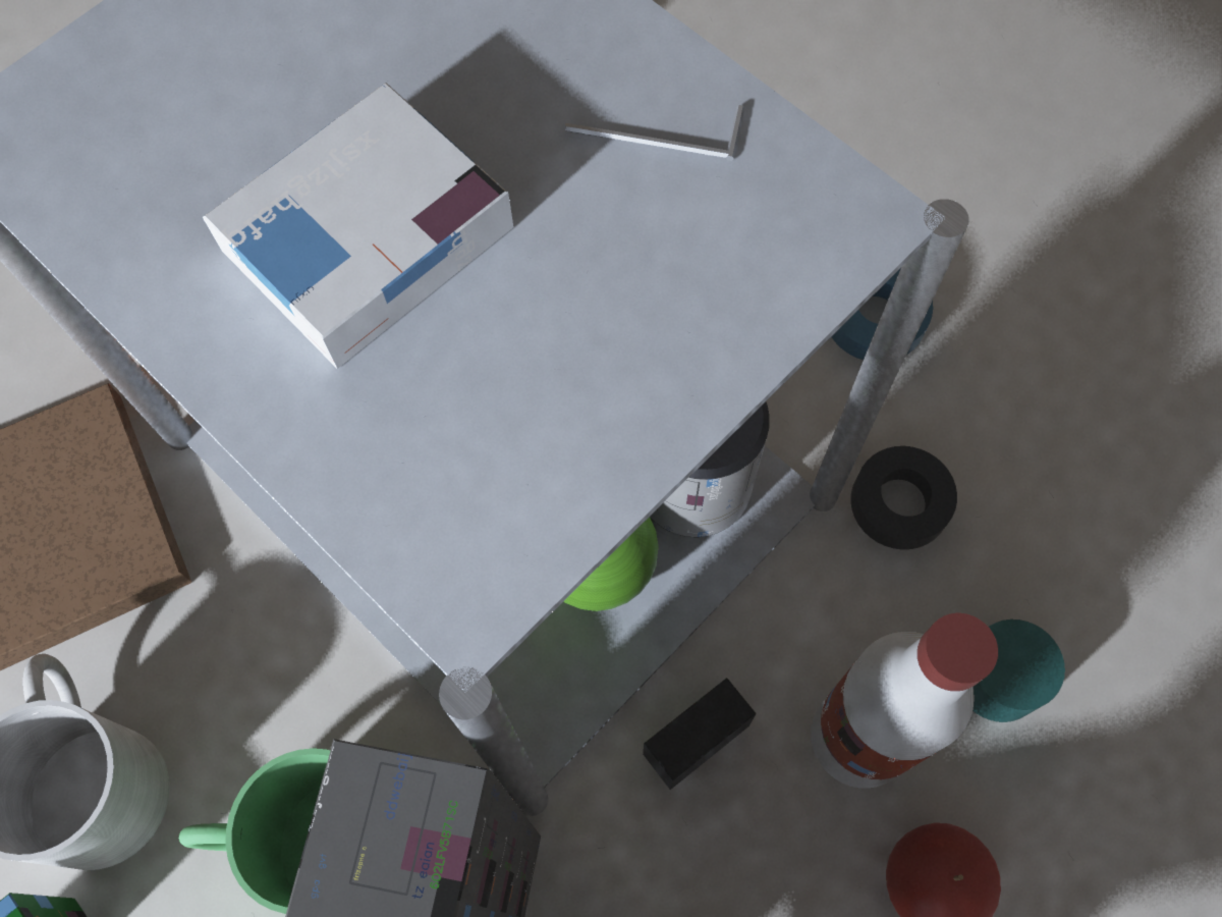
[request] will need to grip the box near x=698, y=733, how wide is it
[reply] about 28 millimeters
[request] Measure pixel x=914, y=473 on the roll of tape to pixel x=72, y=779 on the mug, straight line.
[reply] about 546 millimeters
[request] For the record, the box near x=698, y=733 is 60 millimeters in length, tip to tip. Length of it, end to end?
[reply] 60 millimeters
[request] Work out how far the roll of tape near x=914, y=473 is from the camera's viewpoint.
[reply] about 714 millimeters
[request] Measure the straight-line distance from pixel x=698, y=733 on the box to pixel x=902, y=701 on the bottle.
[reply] about 146 millimeters
